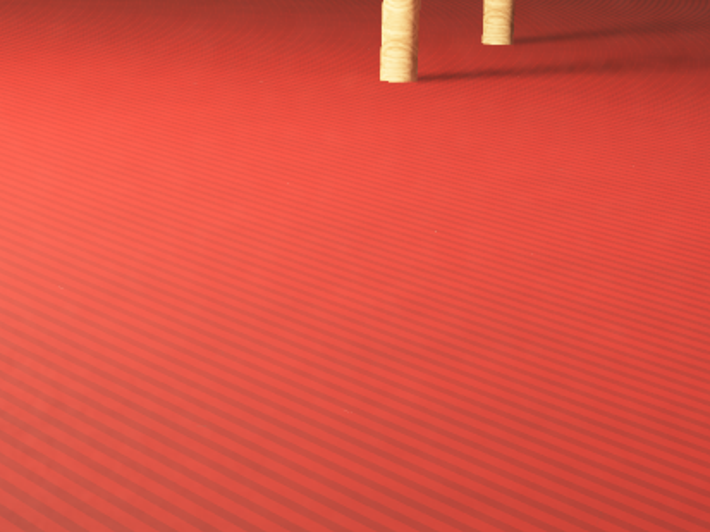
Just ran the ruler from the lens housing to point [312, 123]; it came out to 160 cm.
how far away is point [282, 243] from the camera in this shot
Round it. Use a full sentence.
The camera is separated from point [282, 243] by 114 cm.
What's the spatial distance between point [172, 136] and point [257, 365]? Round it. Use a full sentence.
Measured point to point, point [172, 136] and point [257, 365] are 64 cm apart.
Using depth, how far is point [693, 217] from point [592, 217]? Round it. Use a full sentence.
Between point [693, 217] and point [592, 217], the distance is 6 cm.
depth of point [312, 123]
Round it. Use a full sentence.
Measured from the camera, point [312, 123] is 160 cm away.
